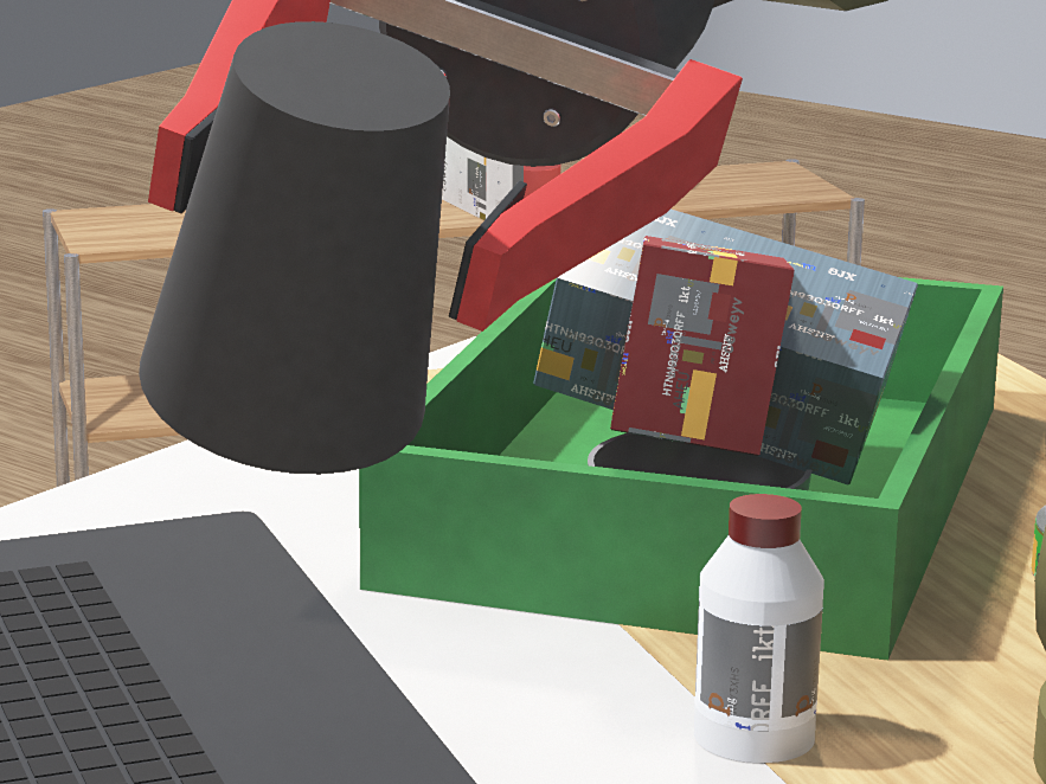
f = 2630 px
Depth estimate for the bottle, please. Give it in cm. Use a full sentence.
Relative to the camera, the bottle sits at a depth of 110.1 centimeters.

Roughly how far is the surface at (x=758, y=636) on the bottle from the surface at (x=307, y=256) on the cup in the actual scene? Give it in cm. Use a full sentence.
The straight-line distance between the surface at (x=758, y=636) on the bottle and the surface at (x=307, y=256) on the cup is 56.9 centimeters.

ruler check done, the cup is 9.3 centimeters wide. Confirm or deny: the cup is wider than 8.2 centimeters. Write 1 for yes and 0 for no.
1

